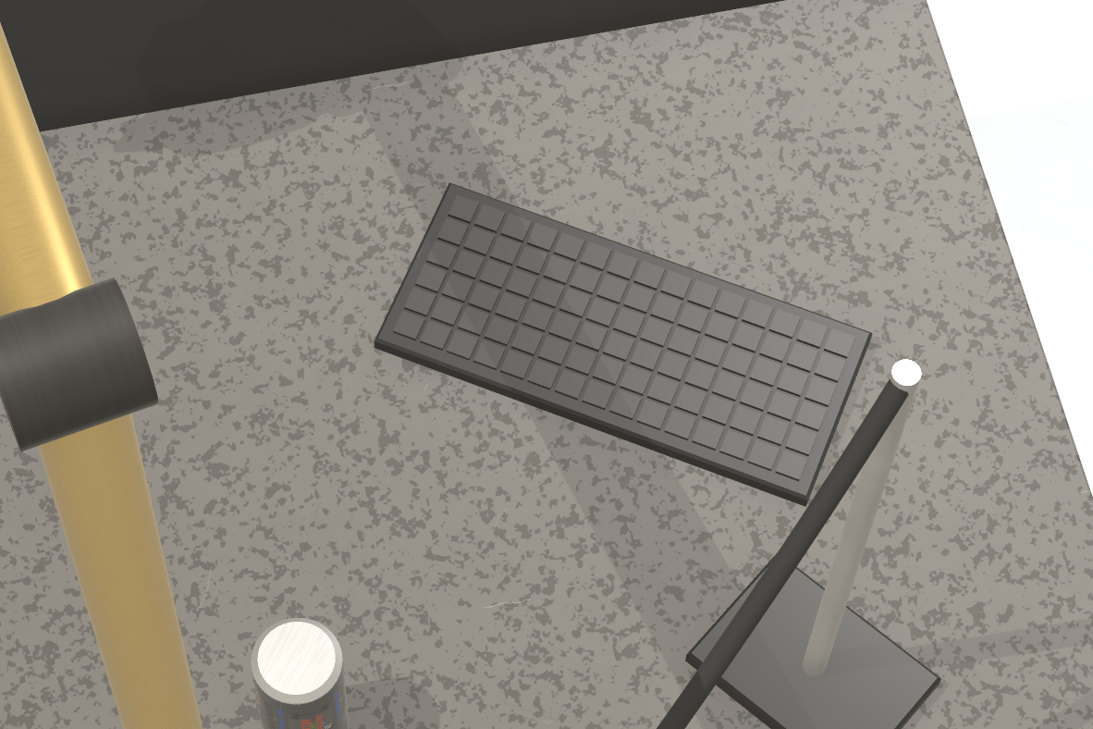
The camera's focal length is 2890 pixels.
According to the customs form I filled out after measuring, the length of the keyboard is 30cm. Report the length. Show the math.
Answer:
Physical size: about 30.0 cm (from the question)
Answer: 30.0 cm
